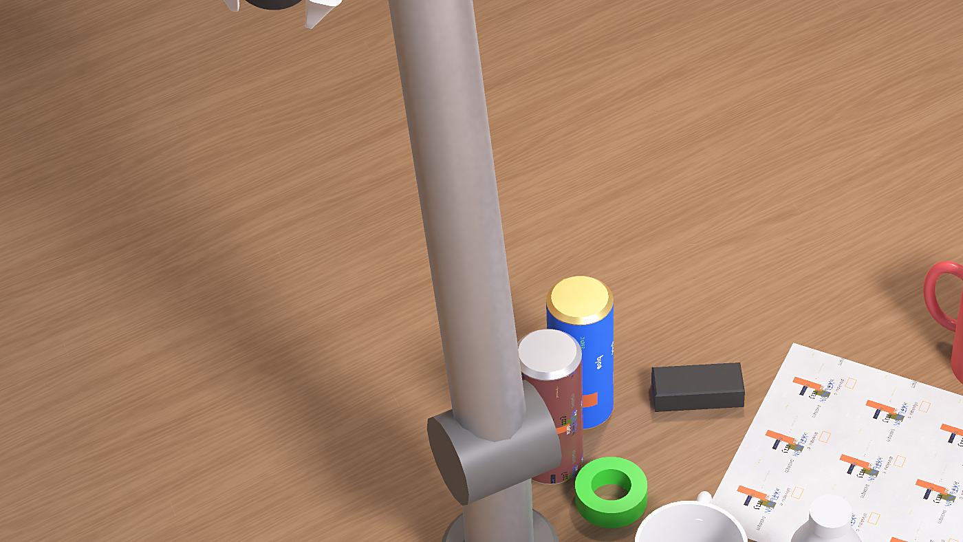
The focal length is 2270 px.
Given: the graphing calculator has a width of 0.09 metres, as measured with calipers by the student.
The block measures 0.04 metres across.
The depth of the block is 1.86 metres.
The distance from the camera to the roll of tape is 1.78 metres.
